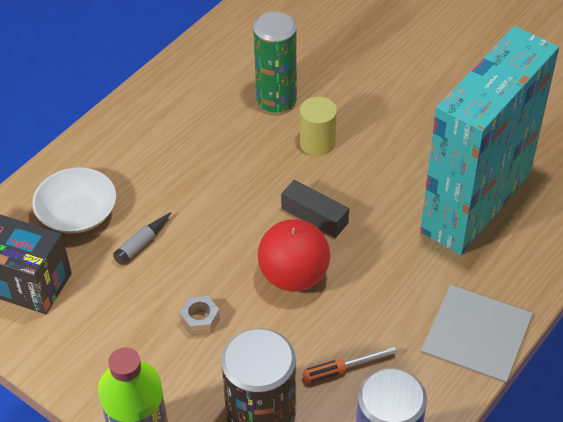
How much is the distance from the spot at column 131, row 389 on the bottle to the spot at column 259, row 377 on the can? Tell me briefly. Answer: Approximately 12.6cm.
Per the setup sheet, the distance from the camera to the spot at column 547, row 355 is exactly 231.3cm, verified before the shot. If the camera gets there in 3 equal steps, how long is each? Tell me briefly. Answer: Going by the figure you gave, it's 77.1cm.
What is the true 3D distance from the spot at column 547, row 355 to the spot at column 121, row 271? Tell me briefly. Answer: 119.1cm
